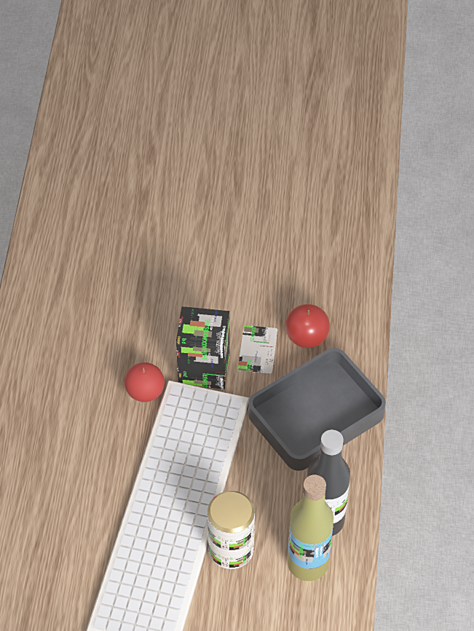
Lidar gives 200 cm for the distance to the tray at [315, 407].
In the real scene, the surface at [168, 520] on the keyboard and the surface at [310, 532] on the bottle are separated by 20 cm, point to point.
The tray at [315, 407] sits 200 cm from the camera.
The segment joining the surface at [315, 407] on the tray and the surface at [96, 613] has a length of 37 cm.
